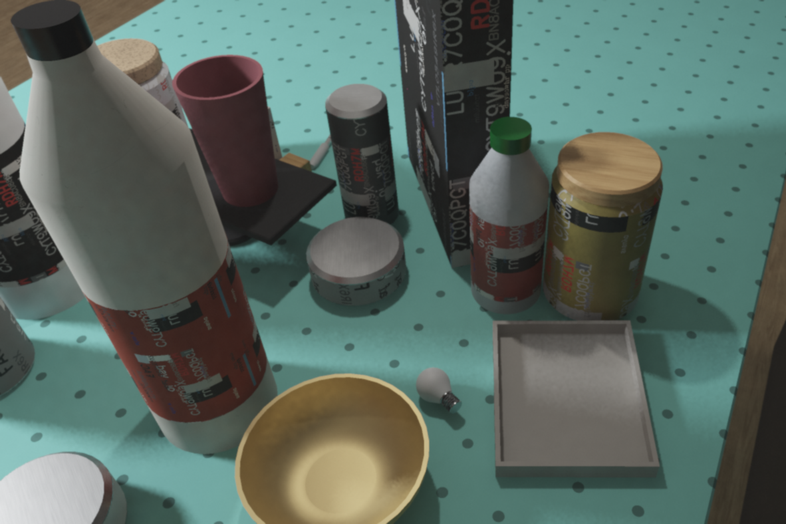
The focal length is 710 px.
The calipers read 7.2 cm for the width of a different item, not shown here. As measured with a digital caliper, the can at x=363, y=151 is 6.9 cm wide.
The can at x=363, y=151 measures 6.9 cm across.
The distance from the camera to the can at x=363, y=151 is 83.8 cm.
